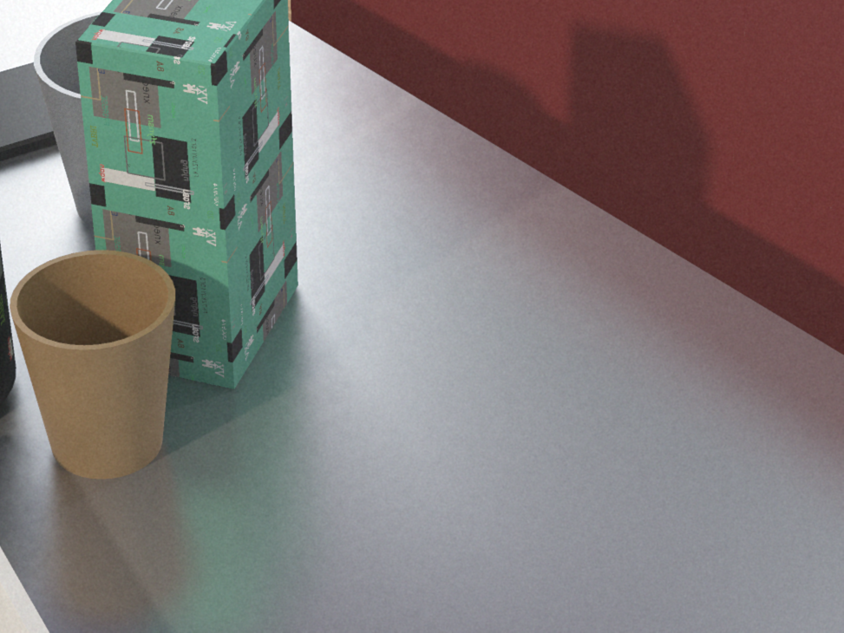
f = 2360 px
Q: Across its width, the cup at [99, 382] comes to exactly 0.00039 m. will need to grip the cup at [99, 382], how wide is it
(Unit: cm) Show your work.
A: 0.00039 m can't be right, so I'll go by the picture.
Depth ≈ 99.3 cm
Edge pixels: (32, 383), (170, 342)
Size in the image = √((170 - 32)² + (383 - 342)²) = 144 px
Real size = depth × size in the image / focal length = 99.3 × 144 / 2360 = 6.1 cm
